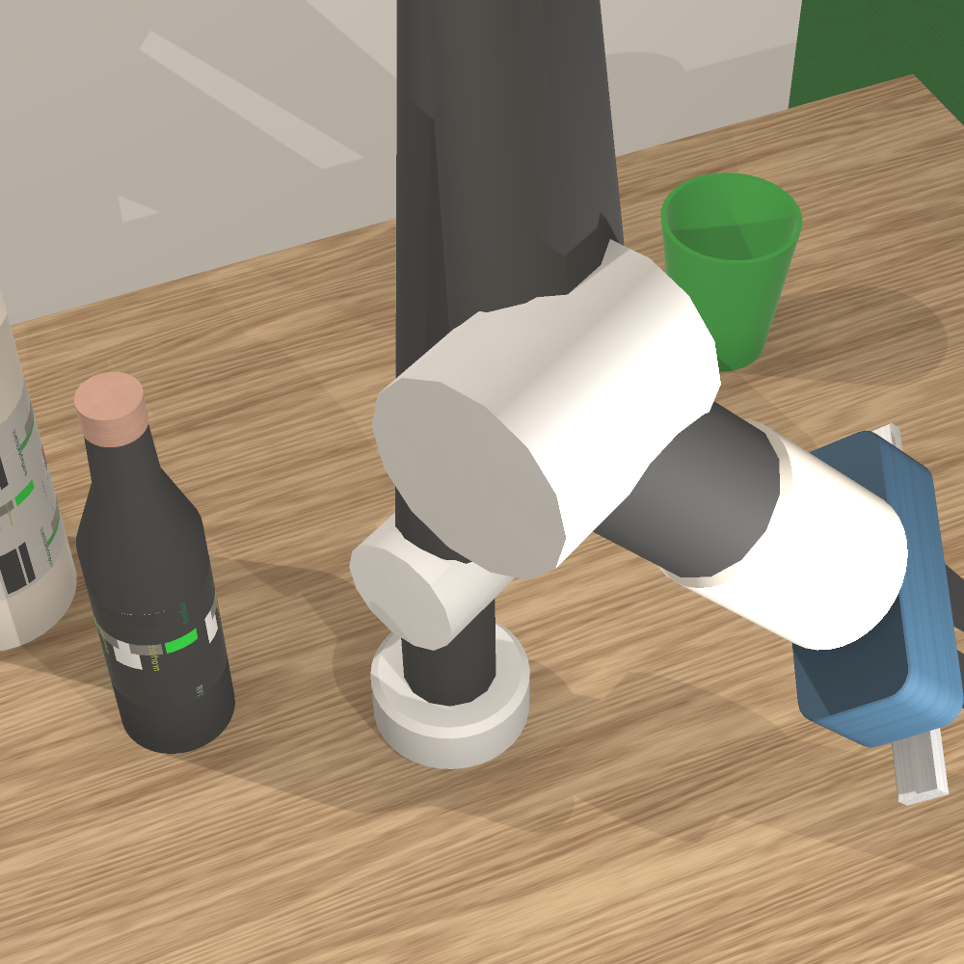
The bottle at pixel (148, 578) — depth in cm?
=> Roughly 88 cm.
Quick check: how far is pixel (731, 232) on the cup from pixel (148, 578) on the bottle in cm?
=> Roughly 46.2 cm.
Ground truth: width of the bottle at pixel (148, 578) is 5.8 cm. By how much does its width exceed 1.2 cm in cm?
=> 4.6 cm.
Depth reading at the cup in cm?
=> Roughly 115.7 cm.
